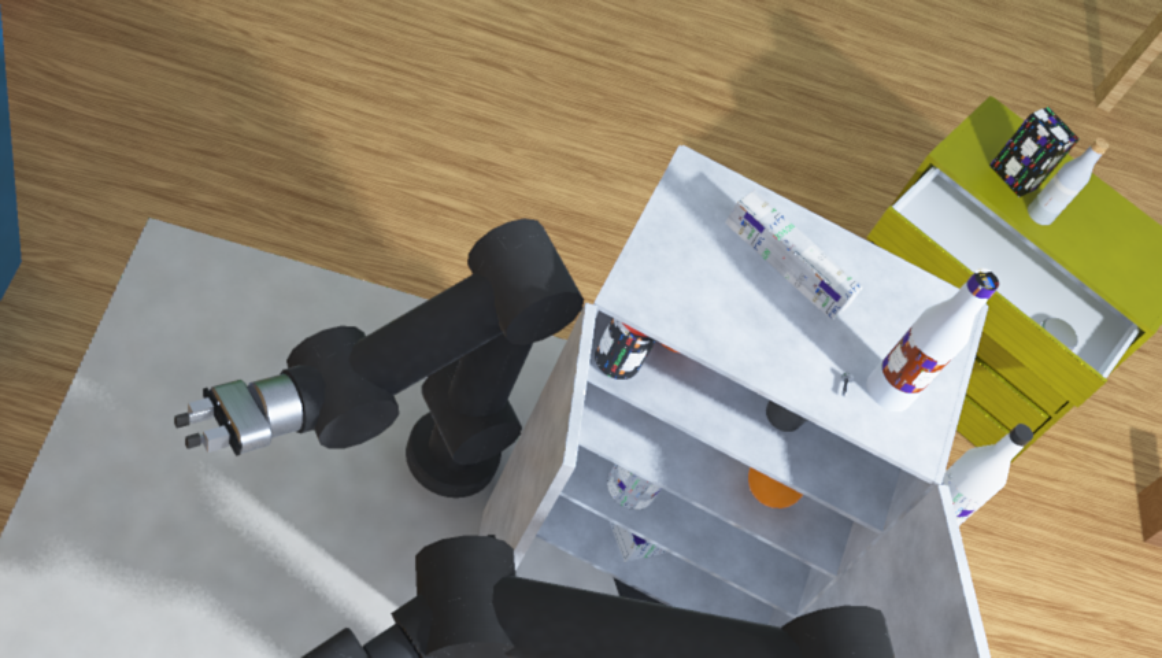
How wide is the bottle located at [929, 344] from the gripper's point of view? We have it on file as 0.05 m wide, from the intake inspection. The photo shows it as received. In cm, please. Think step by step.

Physical size ≈ 5.0 cm (your figure)
So the width is 5.0 cm.
